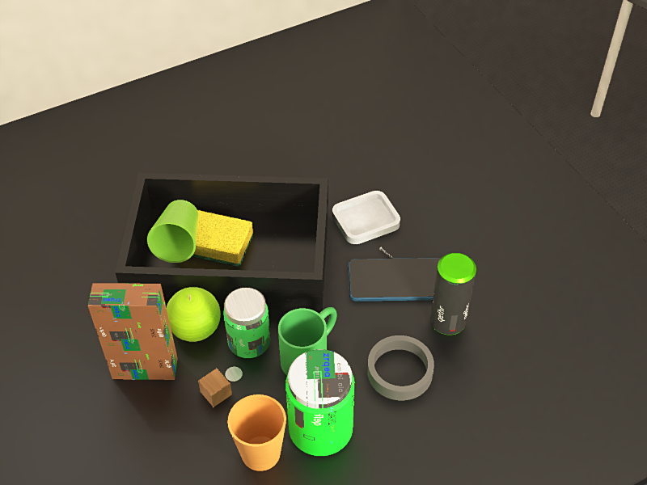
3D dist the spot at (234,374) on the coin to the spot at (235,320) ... 0.1 m
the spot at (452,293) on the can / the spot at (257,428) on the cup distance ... 0.32 m
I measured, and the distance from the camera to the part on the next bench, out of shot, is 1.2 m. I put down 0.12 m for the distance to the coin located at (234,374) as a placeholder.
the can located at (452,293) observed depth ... 1.31 m
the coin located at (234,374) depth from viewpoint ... 1.35 m
